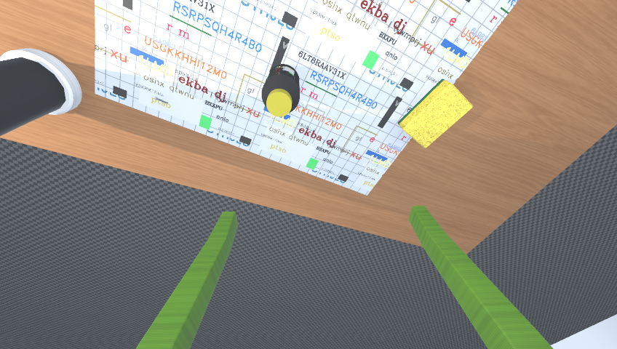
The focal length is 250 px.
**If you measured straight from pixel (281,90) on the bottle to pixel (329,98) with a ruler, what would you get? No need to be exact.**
About 0.13 m.

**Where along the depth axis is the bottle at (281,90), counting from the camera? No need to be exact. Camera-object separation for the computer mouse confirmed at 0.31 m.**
Looks like 0.29 m.

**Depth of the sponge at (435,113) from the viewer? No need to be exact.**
Estimated at 0.39 m.

